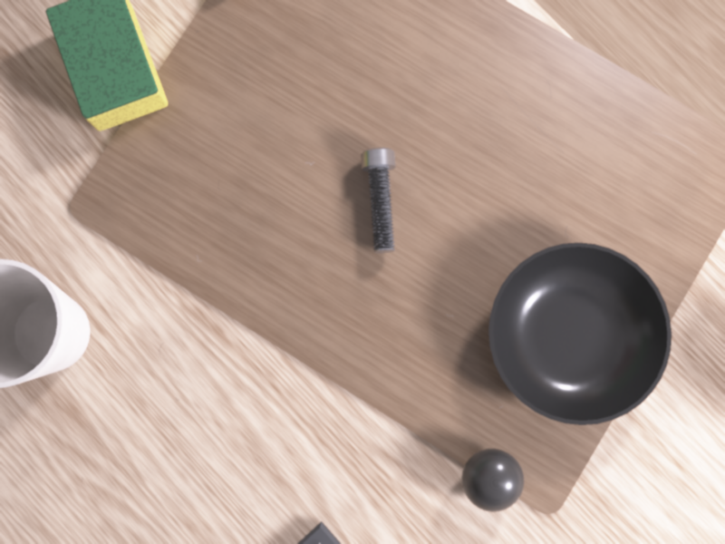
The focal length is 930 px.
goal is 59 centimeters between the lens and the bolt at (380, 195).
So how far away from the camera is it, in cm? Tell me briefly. The bolt at (380, 195) is at a depth of 67 centimeters.
